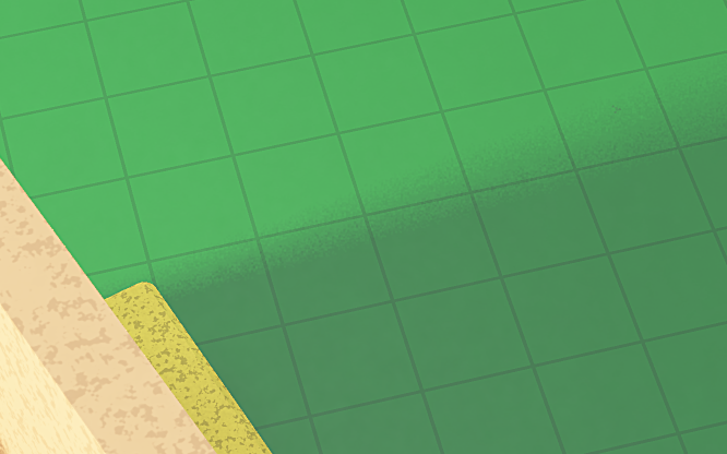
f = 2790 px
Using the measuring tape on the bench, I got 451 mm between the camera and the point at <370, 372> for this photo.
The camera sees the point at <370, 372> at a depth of 451 mm.
